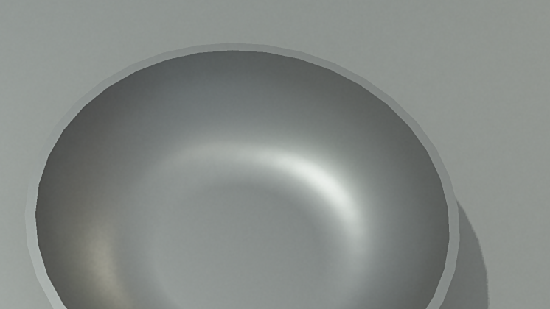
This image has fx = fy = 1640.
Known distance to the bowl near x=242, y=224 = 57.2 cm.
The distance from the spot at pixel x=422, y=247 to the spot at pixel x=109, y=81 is 12.2 cm.
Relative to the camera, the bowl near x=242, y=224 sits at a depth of 57.2 cm.
